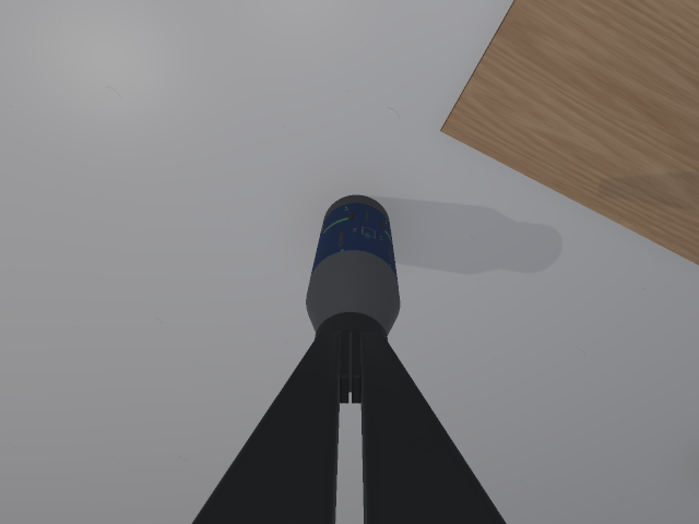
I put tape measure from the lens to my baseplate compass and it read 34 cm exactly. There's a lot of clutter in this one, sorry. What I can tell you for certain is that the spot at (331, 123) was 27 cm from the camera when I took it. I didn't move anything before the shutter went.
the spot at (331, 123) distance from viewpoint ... 27 cm.
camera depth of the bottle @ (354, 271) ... 20 cm.
